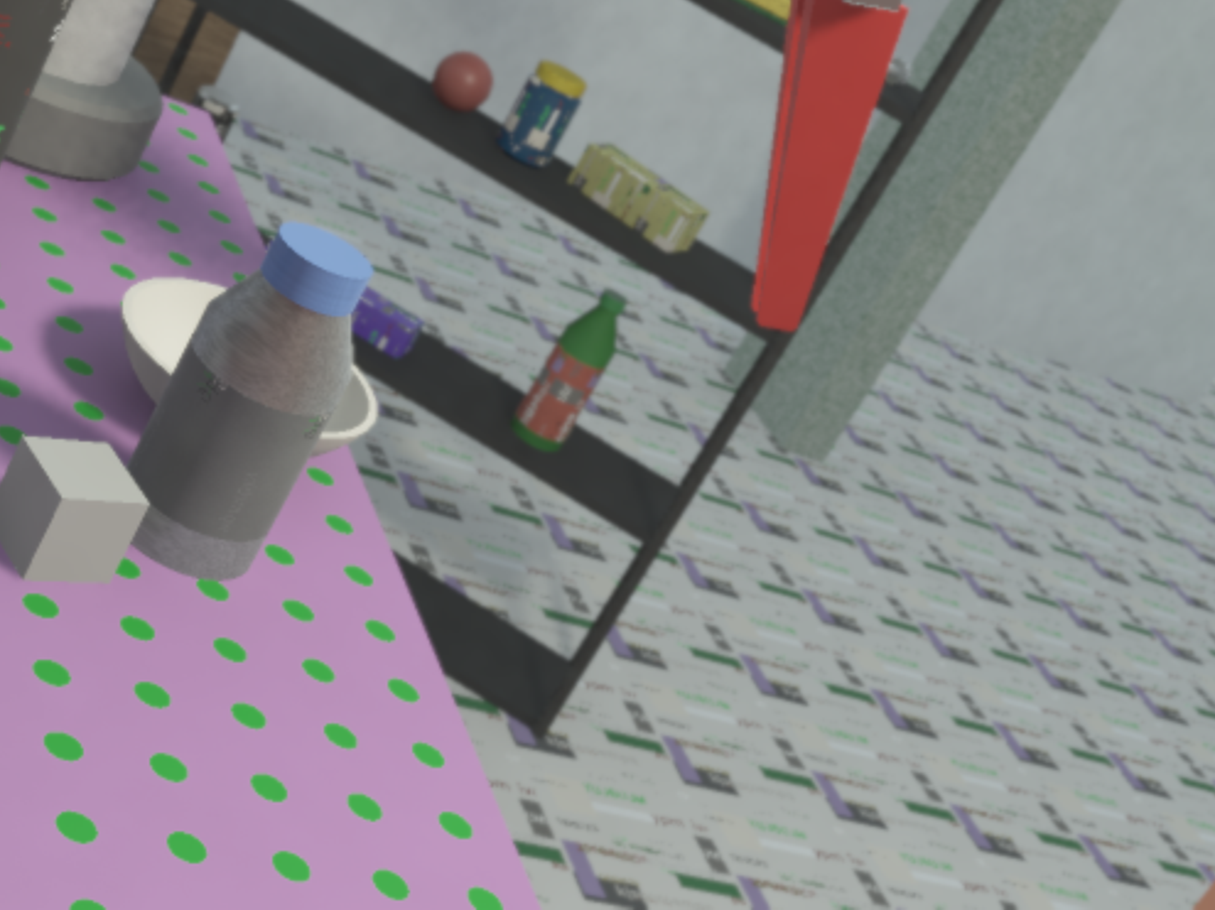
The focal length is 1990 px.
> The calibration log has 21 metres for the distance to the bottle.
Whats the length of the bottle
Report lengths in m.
0.109 metres.
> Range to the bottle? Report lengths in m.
It looks closer to 0.571 metres, so I'd double-check that 21 metres.
